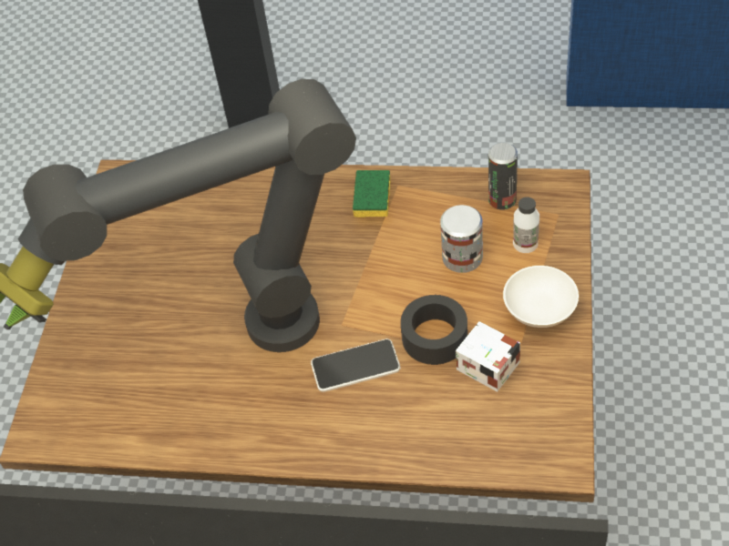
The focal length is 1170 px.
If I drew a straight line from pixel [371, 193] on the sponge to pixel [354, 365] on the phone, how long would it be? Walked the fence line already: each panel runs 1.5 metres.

roughly 0.38 metres

